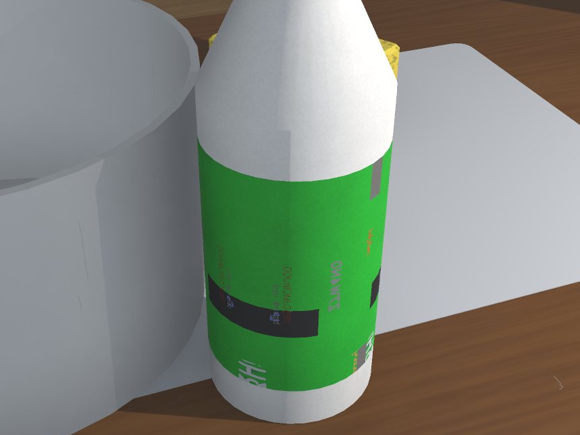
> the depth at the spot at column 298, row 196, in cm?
Roughly 23.4 cm from the viewpoint.
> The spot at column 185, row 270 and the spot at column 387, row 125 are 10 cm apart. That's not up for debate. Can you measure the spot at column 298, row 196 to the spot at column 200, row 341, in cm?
I get 10.7 cm.
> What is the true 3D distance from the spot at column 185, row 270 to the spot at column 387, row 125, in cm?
It comes to 10 cm.
